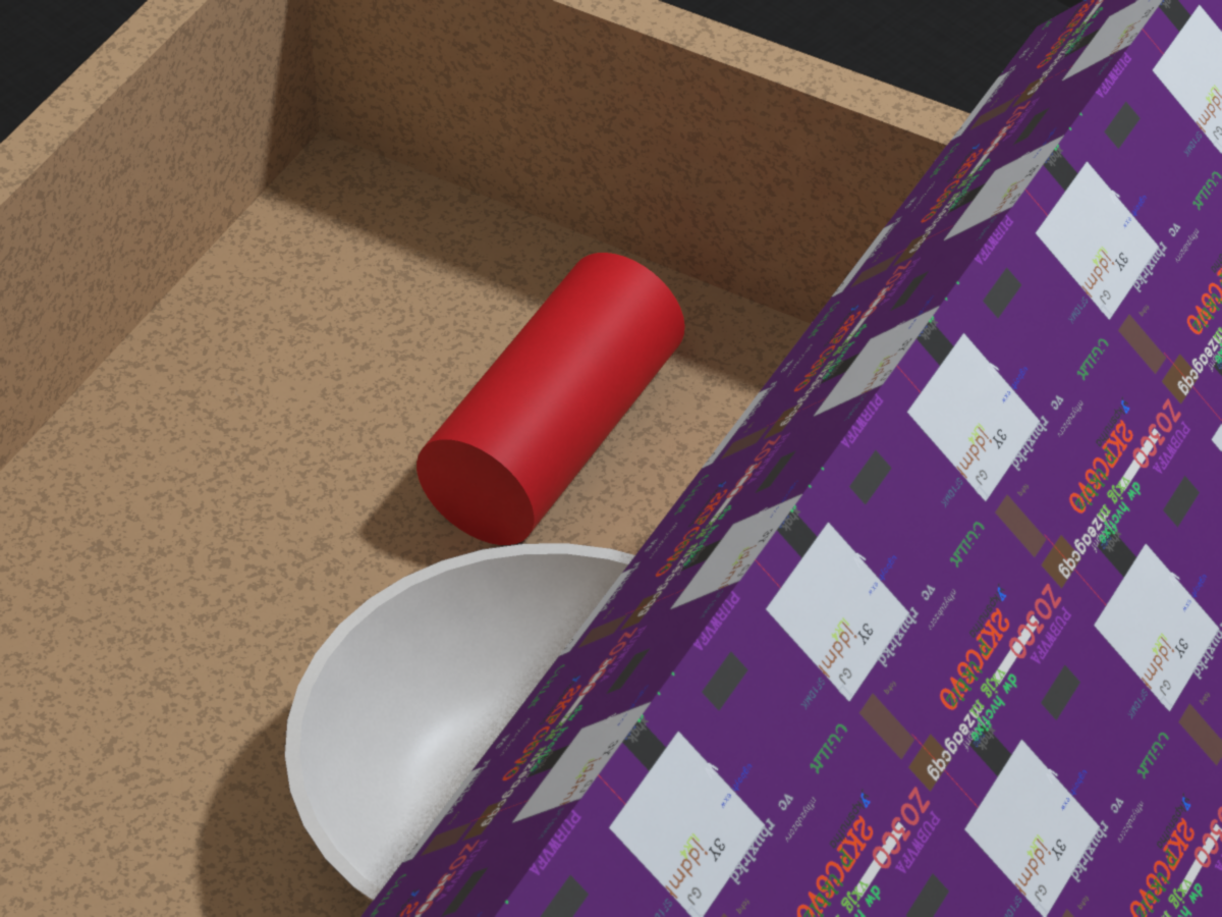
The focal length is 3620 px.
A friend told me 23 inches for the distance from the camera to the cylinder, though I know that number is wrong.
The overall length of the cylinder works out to 3 inches.
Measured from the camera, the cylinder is 32.3 inches away.
